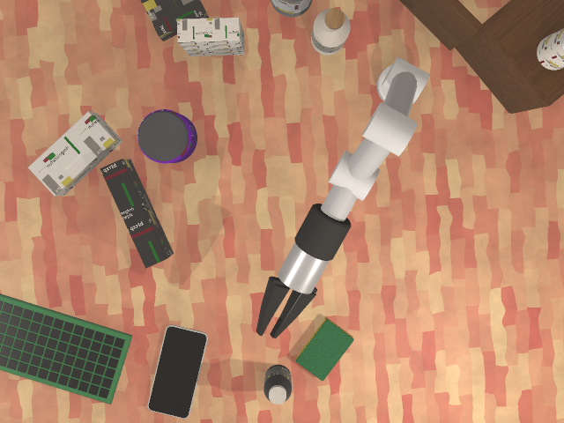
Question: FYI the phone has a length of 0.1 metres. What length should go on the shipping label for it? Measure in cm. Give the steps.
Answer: Actual size = 10.0 cm (as stated)
No estimate is needed, so the answer is 10.0 cm.
